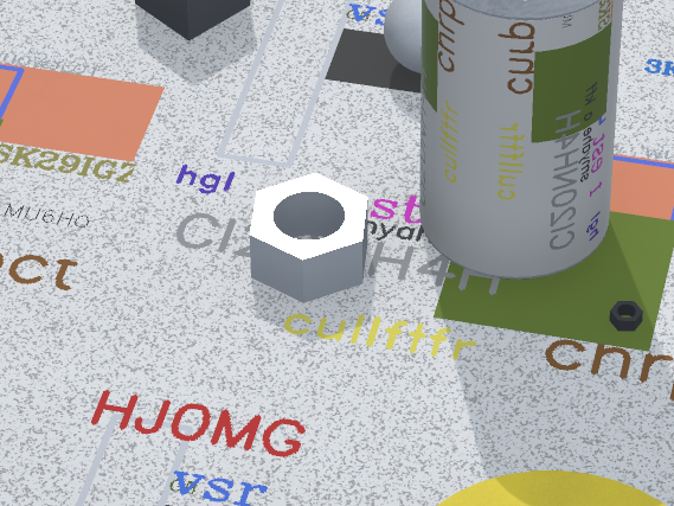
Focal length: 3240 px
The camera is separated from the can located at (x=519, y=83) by 1046 millimeters.
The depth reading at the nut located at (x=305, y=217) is 1122 millimeters.
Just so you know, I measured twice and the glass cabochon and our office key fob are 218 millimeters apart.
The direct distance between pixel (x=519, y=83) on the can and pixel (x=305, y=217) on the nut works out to 112 millimeters.
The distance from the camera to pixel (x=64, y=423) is 1063 millimeters.
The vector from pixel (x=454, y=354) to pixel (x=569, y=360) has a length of 38 millimeters.
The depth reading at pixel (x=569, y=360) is 1082 millimeters.
